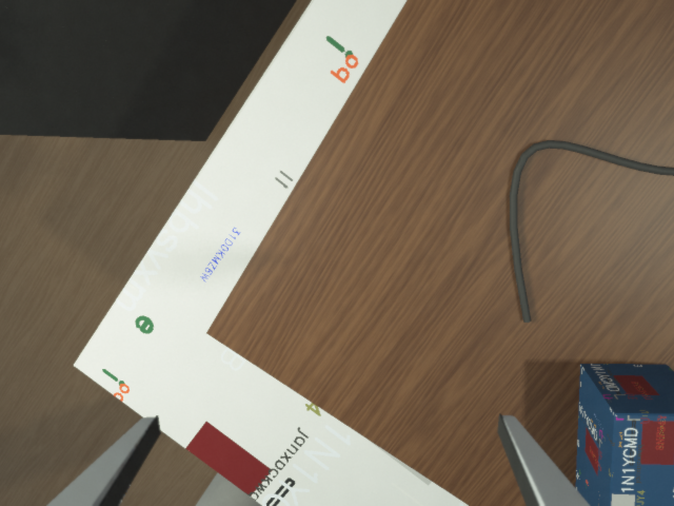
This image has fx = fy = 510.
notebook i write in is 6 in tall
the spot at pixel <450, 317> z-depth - 12.9 in
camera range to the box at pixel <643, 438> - 10 in
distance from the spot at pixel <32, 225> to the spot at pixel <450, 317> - 48.9 in
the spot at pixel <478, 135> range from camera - 11.9 in
